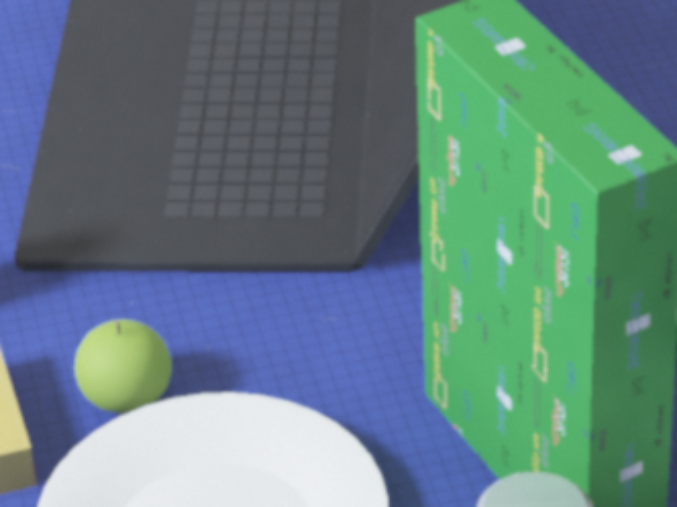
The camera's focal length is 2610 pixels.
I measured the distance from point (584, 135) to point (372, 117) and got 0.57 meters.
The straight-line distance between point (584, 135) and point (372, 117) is 0.57 meters.
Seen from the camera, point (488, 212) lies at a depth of 1.78 meters.
